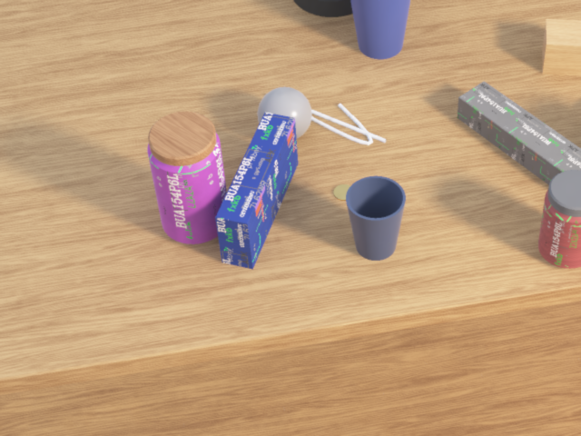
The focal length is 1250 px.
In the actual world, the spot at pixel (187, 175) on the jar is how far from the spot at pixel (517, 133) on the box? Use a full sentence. From the spot at pixel (187, 175) on the jar to the spot at pixel (517, 133) on the box it is 0.41 m.
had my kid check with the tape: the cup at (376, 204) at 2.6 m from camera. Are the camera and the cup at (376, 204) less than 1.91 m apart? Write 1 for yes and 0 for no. 0
